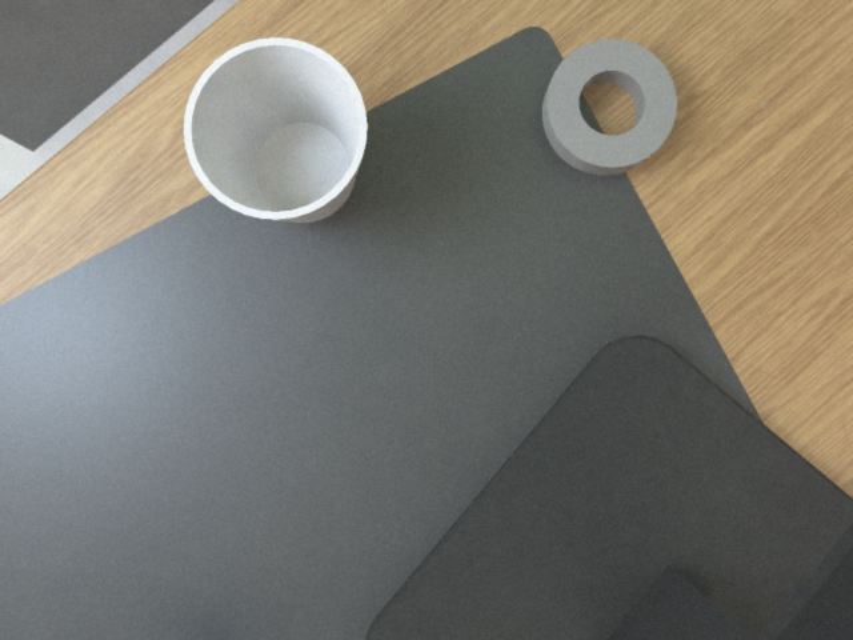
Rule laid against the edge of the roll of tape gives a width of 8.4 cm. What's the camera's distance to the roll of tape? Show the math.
Physical size = 8.4 cm (given)
Edge pixels: (552, 78), (667, 136)
Apparent size = √((667 - 552)² + (136 - 78)²) = 129 px
Focal length ≈ 910 px
Depth = focal length × physical size / apparent size = 910 × 8.4 / 129 = 59.3 cm
